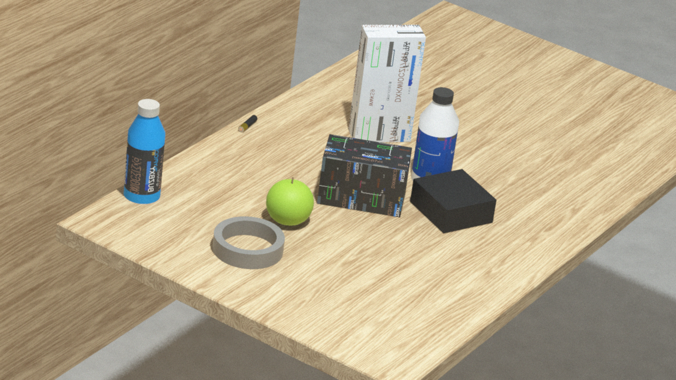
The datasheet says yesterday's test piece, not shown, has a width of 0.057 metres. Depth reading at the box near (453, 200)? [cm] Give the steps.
Physical span ~ 10.7 cm
Edges: (416, 208), (489, 193)
Span in pixels = sqrt((489 - 416)**2 + (208 - 193)**2) = 75 px
Focal length ~ 2240 px
Depth = focal length * physical span / span in pixels = 2240 * 10.7 / 75 = 319.6 cm
